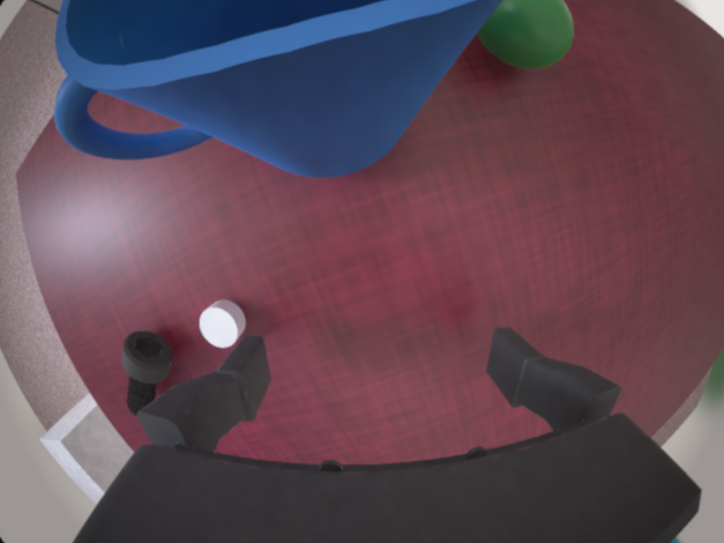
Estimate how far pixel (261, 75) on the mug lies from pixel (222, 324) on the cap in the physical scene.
roughly 12.5 centimeters
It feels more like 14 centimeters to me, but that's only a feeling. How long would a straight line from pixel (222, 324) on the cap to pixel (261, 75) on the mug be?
I'd say 12.5 centimeters.
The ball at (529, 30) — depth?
Its depth is about 6.8 centimeters.
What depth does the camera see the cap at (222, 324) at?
Depth: 12.3 centimeters.
